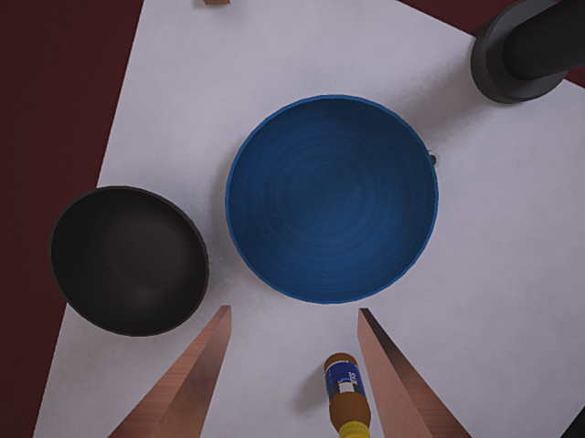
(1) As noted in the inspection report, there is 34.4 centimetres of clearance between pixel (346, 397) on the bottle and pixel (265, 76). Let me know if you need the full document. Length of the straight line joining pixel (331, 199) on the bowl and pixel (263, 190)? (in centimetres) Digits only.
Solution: 7.5
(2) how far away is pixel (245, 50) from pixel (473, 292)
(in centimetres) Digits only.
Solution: 37.4
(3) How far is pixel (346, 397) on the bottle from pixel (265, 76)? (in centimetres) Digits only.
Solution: 34.4
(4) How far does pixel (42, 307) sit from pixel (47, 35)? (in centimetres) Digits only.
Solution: 104
